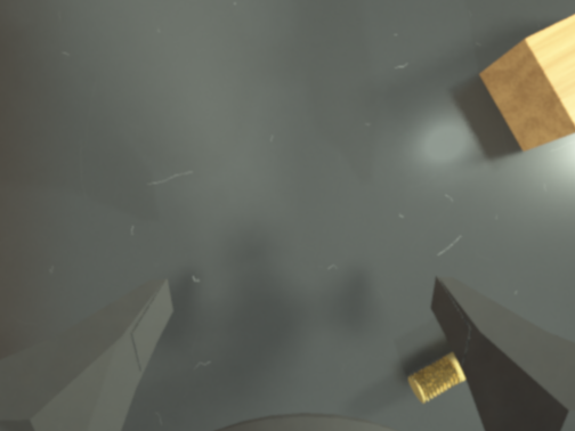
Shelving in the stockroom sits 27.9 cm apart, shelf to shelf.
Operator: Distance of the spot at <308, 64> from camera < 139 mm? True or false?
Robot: false
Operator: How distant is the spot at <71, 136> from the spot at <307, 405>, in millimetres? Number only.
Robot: 160
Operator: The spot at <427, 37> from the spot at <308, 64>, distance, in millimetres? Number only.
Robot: 69
